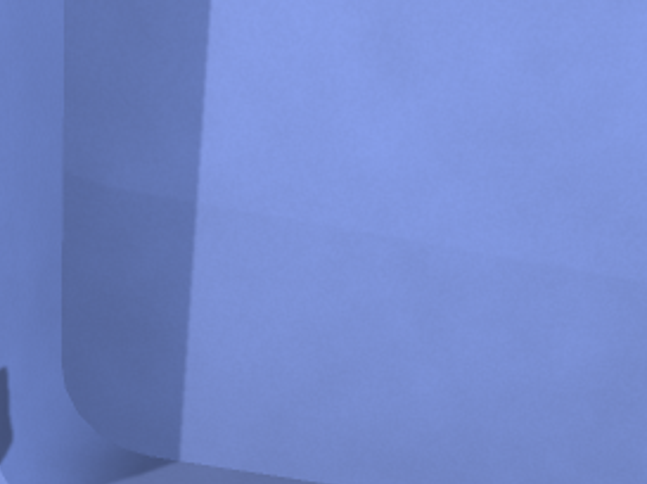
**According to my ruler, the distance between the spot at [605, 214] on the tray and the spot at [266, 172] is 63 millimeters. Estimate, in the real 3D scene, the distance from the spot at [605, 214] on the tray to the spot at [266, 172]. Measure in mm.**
63 millimeters.

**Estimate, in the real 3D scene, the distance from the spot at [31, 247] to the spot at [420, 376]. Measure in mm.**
Roughly 75 millimeters.

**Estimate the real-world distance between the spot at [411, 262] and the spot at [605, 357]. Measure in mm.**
Roughly 43 millimeters.

